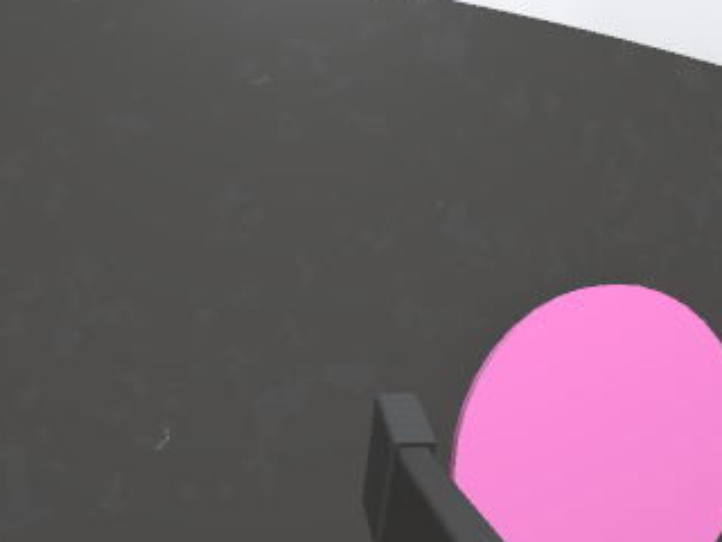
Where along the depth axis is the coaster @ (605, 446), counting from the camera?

209 millimetres

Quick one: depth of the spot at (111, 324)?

190 millimetres

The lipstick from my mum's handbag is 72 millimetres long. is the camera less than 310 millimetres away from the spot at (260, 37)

yes

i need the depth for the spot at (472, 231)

211 millimetres

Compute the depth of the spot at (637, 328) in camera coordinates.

214 millimetres

